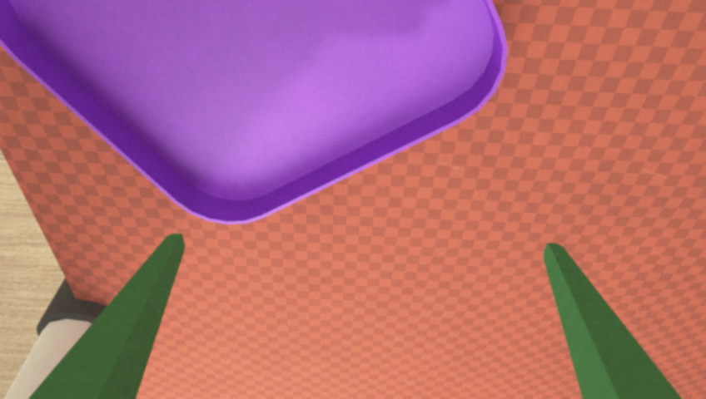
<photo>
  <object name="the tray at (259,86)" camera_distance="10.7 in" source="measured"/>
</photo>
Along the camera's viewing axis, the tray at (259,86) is 10.7 in out.
